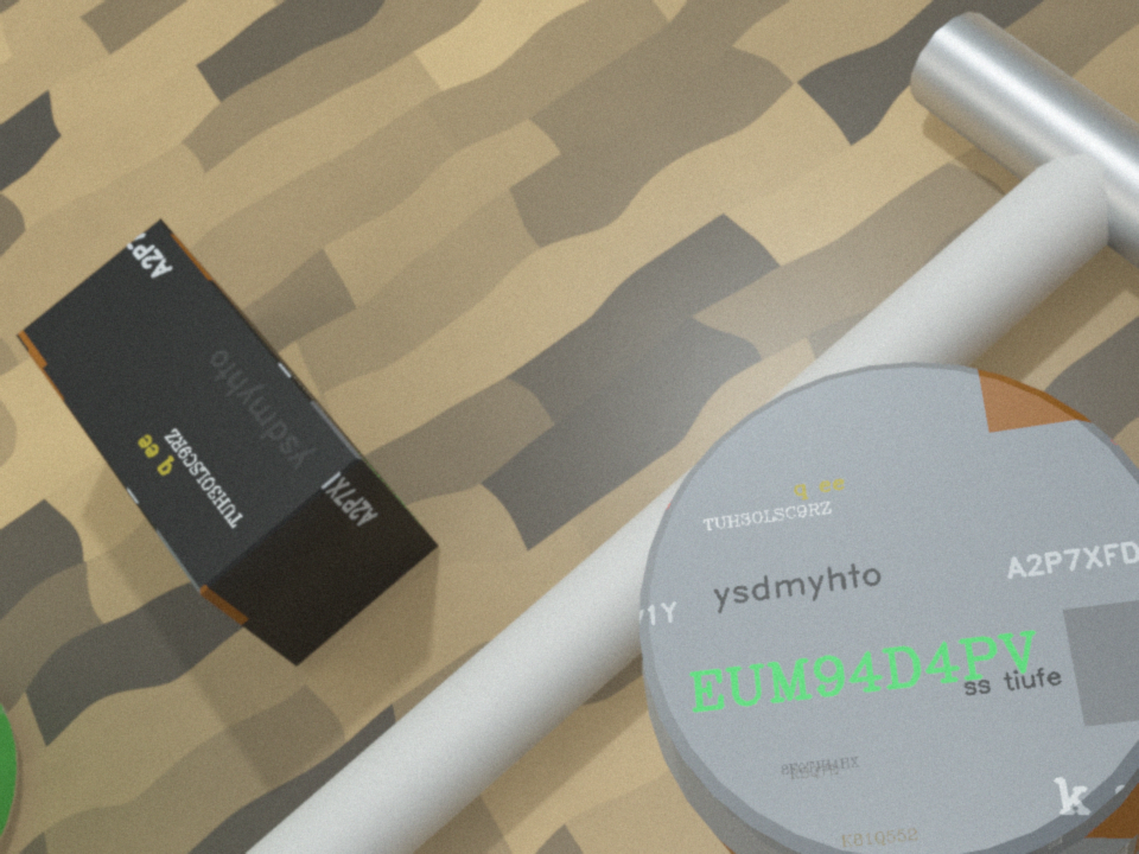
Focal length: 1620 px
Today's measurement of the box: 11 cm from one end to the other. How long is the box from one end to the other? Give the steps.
Real span ≈ 11.0 cm, as given
No estimate is needed, so the answer is 11.0 cm.
